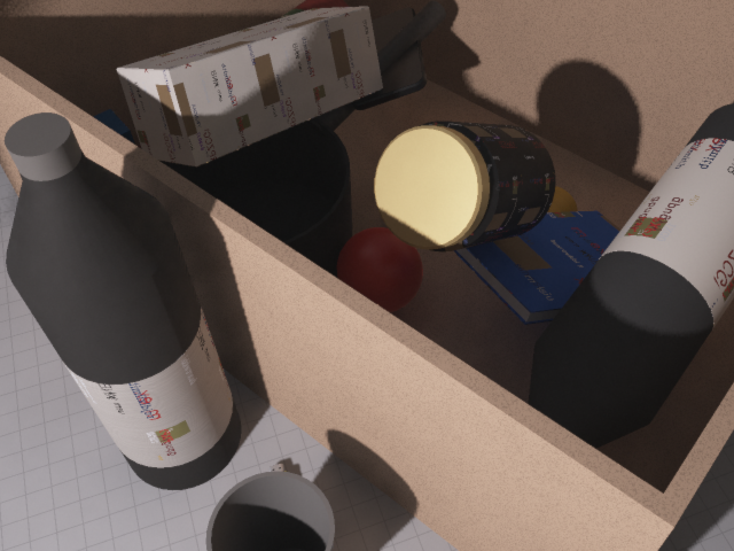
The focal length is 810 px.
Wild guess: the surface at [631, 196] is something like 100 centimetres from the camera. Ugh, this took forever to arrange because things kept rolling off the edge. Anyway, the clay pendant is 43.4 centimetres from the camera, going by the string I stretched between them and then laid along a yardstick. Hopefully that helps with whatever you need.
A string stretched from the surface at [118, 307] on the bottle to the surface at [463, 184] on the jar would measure 21.3 centimetres.
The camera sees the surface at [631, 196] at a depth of 76 centimetres.
